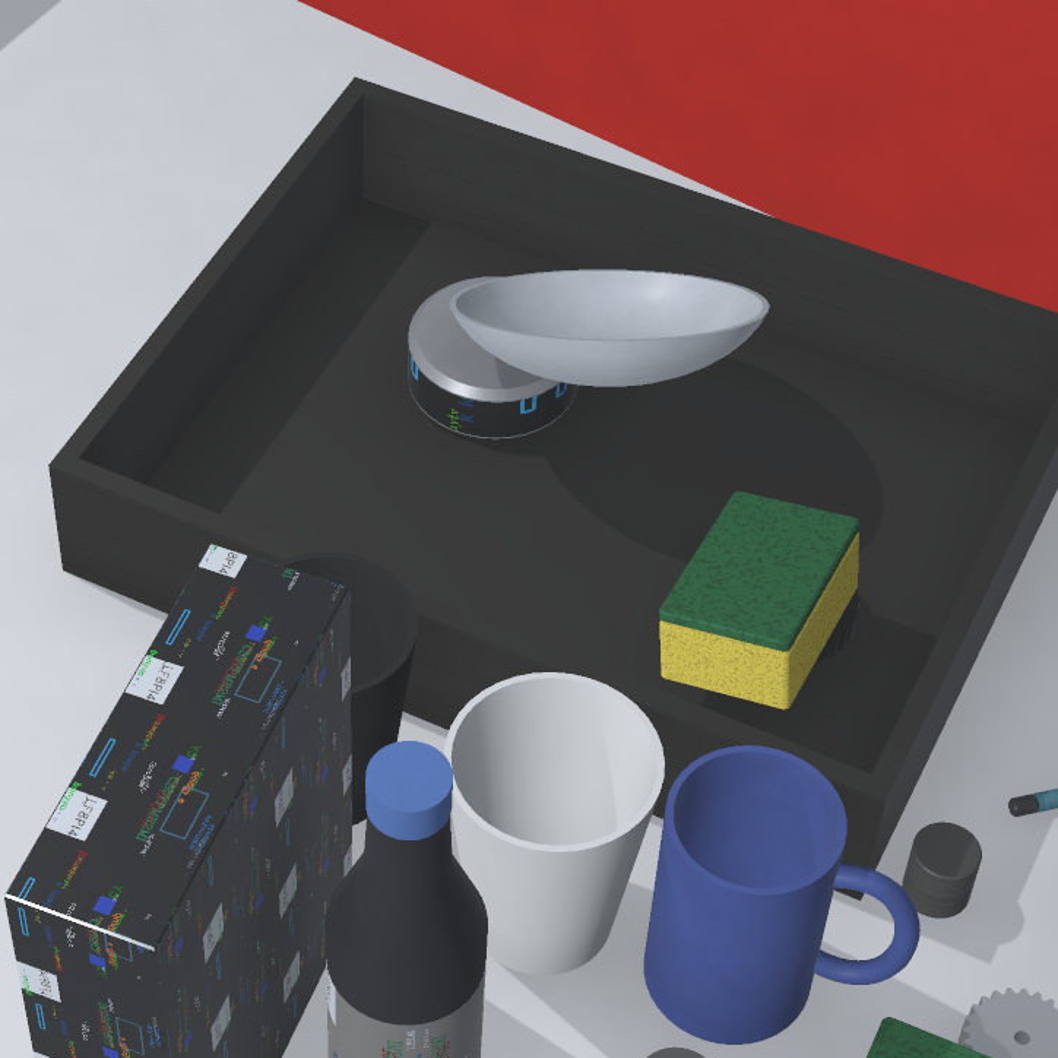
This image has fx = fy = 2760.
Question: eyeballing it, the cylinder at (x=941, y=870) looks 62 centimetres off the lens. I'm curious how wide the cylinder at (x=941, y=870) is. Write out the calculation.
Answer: Distance ≈ 115.4 cm
Edge pixels: (909, 861), (973, 879)
Size in pixels = sqrt((973 - 909)^2 + (879 - 861)^2) = 66 px
Real size = distance * size in pixels / focal length = 115.4 * 66 / 2760 = 2.8 cm
